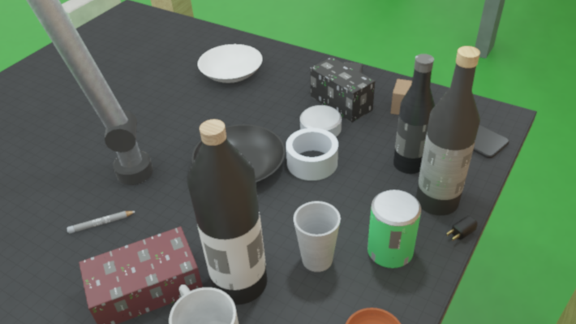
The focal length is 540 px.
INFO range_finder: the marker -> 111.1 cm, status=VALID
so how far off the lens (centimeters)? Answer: 111.1 cm.
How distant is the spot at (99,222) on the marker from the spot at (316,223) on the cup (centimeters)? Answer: ~45.8 cm.
